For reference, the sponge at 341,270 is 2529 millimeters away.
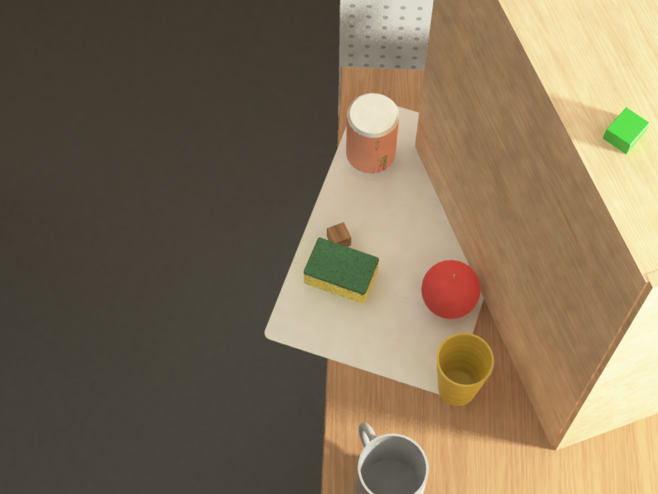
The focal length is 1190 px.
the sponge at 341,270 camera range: 2529 millimeters.
